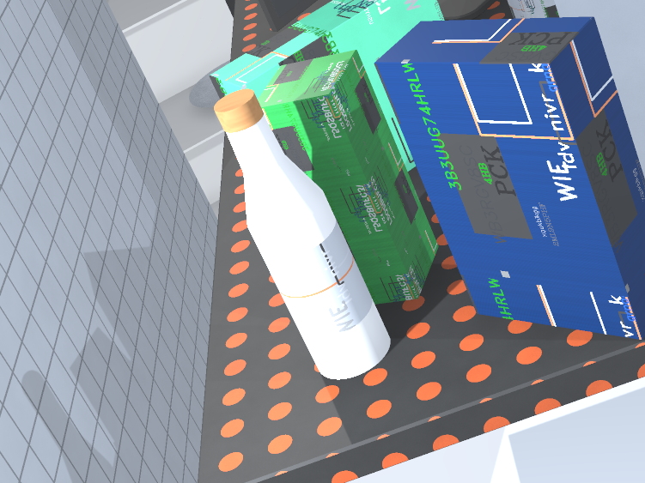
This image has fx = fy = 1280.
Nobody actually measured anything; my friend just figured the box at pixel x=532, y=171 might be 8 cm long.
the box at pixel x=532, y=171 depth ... 85.1 cm
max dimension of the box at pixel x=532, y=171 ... 23.3 cm
